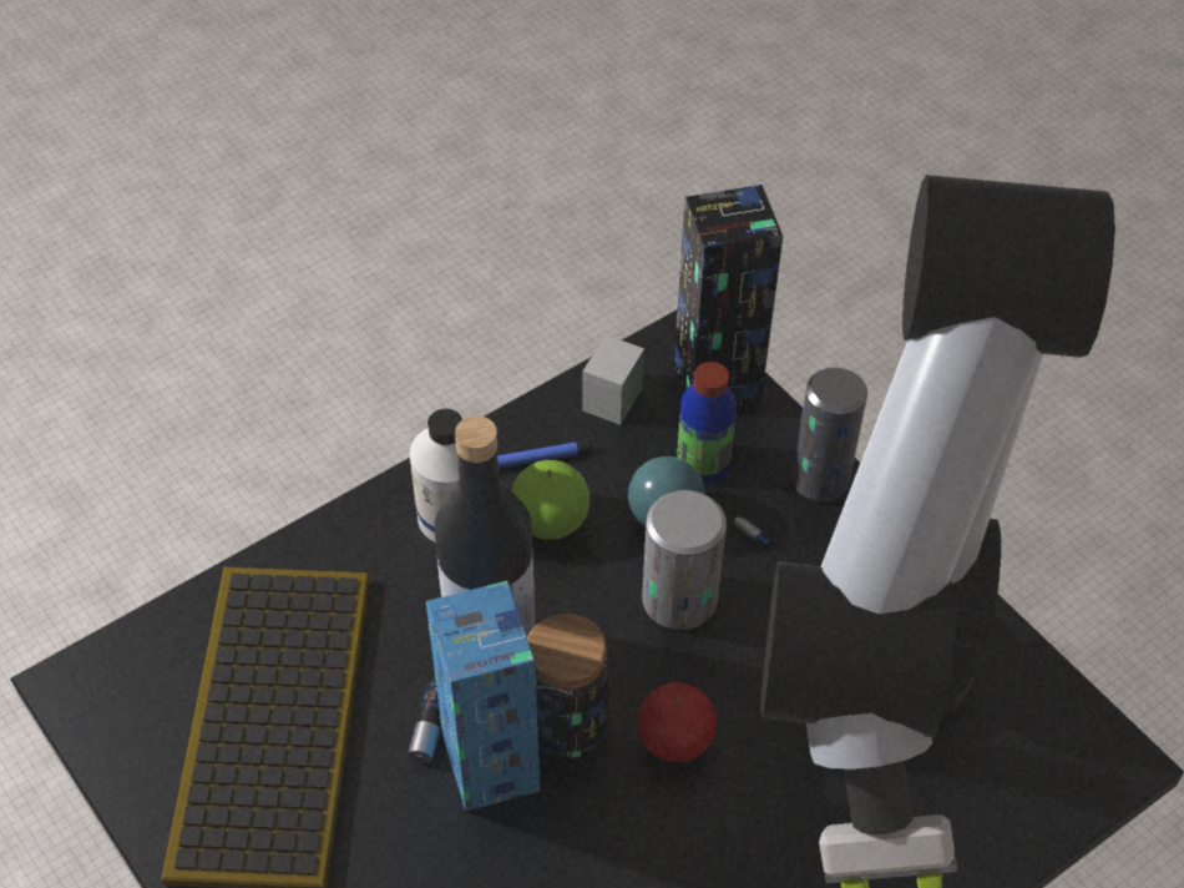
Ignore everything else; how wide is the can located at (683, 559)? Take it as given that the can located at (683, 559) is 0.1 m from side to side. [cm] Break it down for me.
Physical span = 10.0 cm (from the question)
So the width is 10.0 cm.
